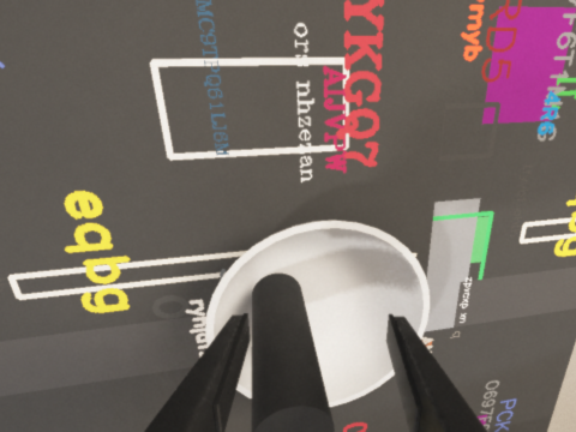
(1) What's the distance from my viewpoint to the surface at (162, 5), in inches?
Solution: 4.9
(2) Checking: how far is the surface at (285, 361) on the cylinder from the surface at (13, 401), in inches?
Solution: 6
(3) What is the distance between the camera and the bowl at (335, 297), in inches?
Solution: 6.7
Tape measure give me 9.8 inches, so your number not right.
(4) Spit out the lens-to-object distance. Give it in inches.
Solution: 9.8
